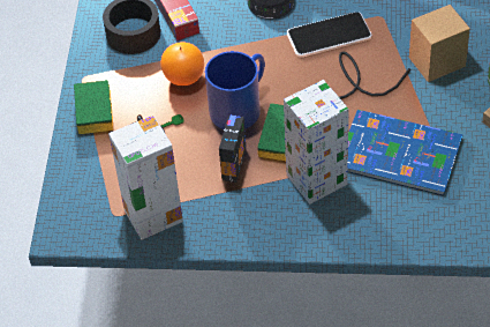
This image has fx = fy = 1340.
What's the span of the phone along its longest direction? 0.14 meters
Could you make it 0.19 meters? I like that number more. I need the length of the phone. 0.14 meters
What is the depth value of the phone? 2.4 meters
